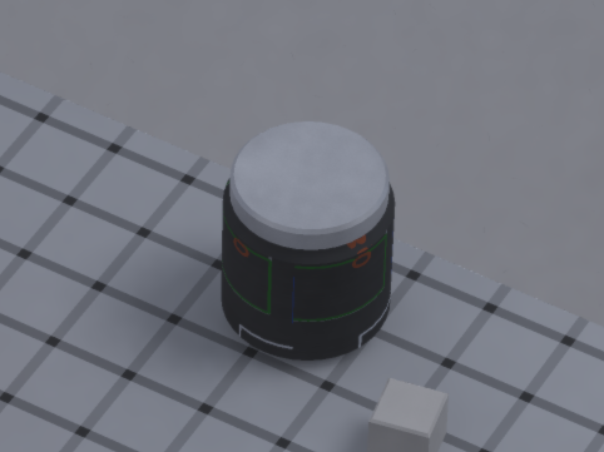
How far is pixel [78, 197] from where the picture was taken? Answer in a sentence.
It's 2.83 meters away.
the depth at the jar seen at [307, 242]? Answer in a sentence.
The depth is 2.69 meters.
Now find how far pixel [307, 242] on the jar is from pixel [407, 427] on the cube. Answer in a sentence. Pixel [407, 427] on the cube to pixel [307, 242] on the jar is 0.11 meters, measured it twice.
I get 0.11 meters.
